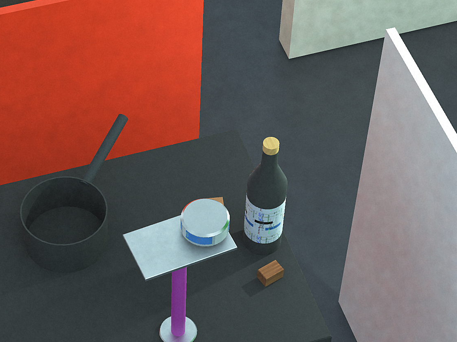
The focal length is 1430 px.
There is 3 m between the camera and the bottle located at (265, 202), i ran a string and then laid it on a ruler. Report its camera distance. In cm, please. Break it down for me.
Distance from the camera ≈ 300.0 cm (your figure)
No estimate is needed, so the answer is 300.0 cm.
